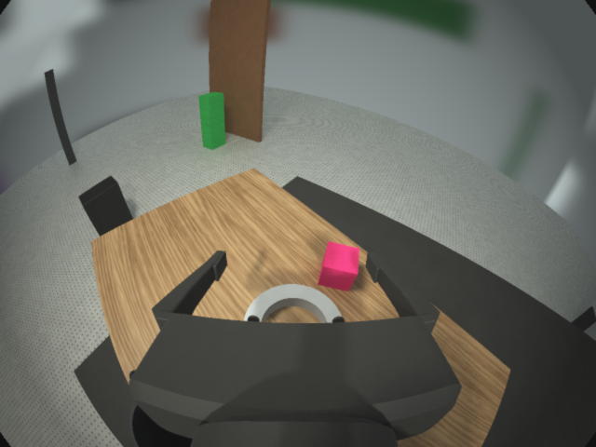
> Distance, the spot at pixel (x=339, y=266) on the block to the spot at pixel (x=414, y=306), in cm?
18
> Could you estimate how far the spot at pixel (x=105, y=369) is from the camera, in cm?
16.6
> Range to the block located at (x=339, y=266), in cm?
27.7
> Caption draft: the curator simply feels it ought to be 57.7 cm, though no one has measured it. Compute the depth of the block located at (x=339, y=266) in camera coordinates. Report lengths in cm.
27.7
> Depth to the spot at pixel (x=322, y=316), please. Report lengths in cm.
25.3
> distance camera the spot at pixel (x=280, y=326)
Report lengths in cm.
7.5
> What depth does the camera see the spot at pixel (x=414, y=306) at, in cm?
9.7
